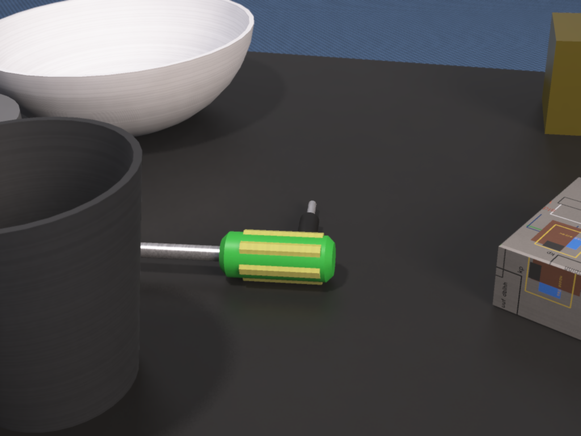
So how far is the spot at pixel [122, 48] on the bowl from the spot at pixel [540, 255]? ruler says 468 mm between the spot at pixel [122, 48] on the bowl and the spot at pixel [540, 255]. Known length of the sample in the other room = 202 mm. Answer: 468 mm
